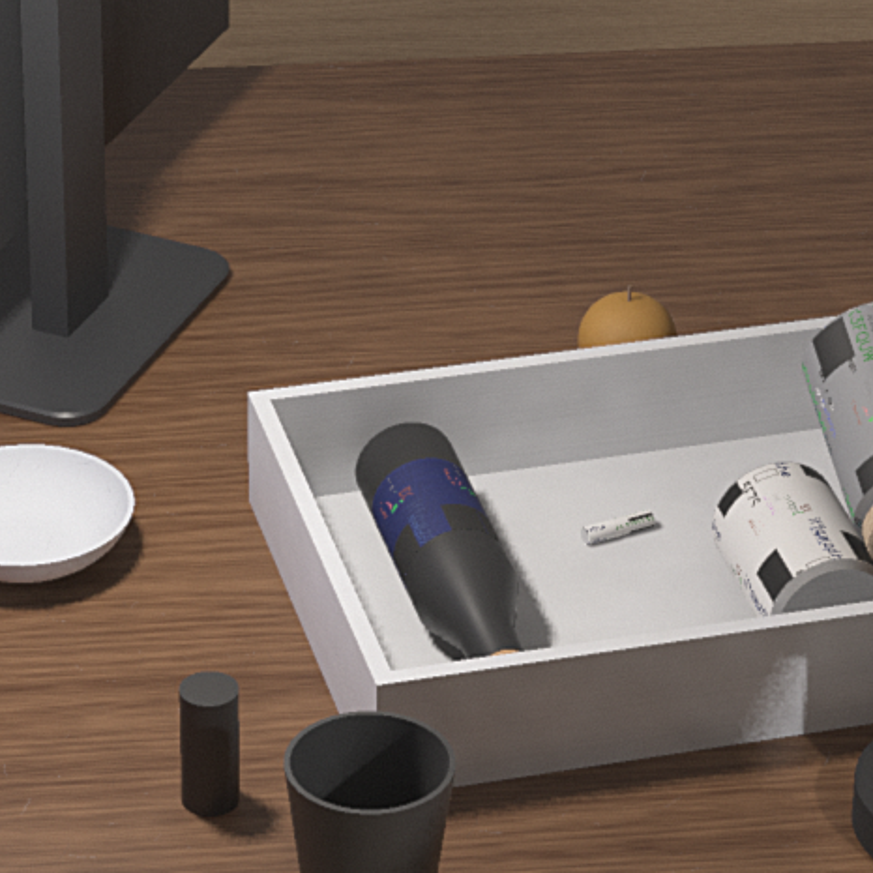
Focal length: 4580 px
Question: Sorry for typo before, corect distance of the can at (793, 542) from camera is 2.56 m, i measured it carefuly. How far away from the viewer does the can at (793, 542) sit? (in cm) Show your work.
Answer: Depth = 256.0 cm (your figure)
No estimate is needed, so the answer is 256.0 cm.
